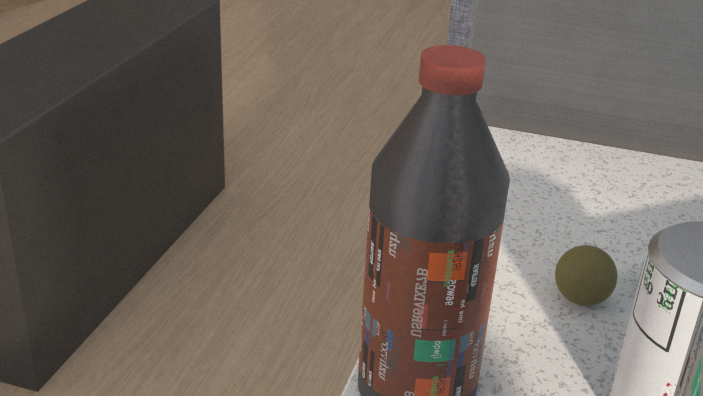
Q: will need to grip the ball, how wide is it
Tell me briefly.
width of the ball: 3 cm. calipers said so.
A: It's 3 cm.
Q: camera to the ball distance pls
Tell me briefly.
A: 43 cm from the camera.
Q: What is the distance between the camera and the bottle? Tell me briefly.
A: That's 32 cm.
